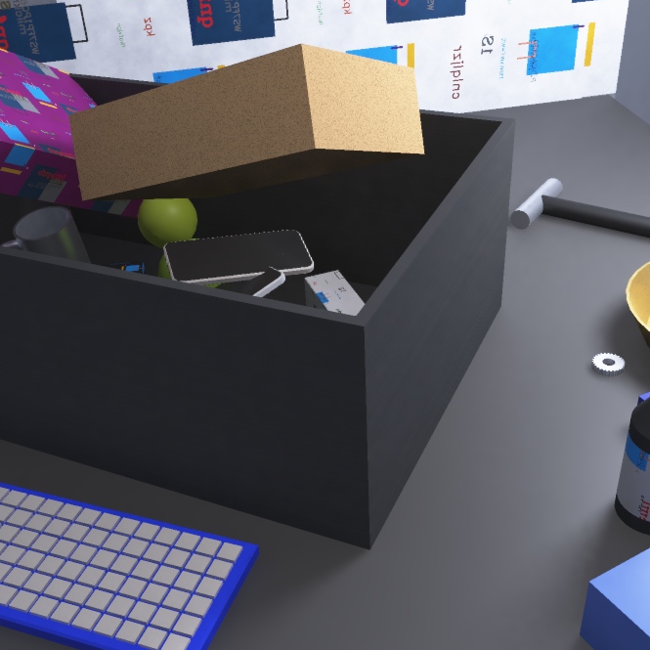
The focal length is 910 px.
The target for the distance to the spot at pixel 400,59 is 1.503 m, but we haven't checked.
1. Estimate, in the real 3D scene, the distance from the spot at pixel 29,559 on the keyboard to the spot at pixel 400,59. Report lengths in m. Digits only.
1.04
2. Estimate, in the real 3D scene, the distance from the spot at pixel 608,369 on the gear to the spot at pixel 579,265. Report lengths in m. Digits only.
0.225
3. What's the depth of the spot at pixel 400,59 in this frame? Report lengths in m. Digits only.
1.485
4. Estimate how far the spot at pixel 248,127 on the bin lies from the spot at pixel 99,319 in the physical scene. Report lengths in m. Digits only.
0.2
